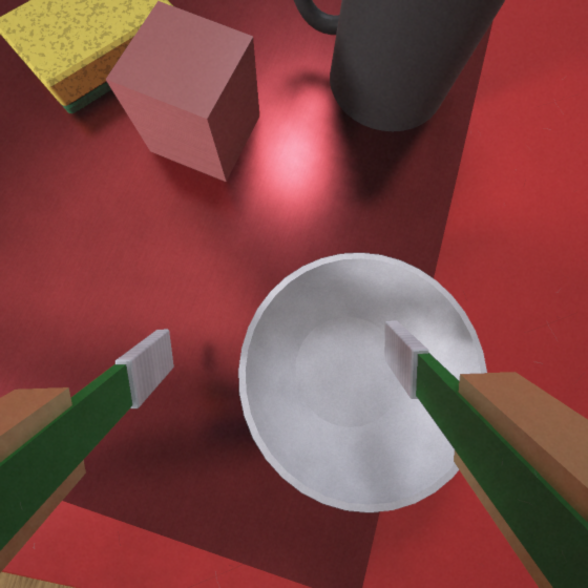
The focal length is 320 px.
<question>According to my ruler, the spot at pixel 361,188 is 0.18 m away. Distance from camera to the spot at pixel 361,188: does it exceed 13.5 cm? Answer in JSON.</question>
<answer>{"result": true}</answer>
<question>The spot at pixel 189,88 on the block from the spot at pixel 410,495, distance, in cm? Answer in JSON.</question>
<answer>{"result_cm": 18.4}</answer>
